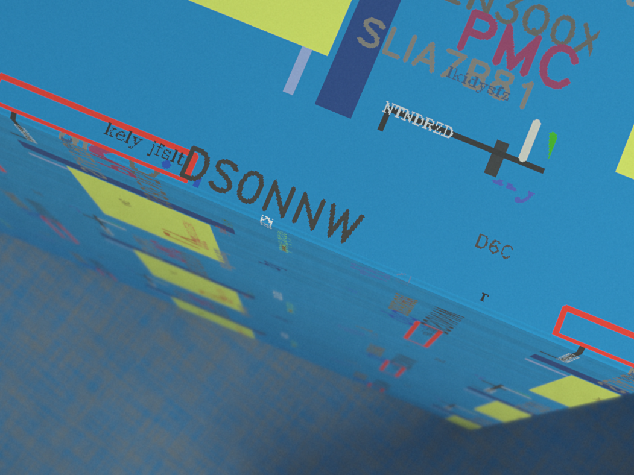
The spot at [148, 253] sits 28.4 centimeters from the camera.
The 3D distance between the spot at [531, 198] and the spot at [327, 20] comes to 3.6 centimeters.
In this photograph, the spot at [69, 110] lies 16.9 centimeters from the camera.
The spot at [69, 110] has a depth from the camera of 16.9 centimeters.
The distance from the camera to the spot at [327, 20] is 17.1 centimeters.
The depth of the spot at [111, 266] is 32.3 centimeters.
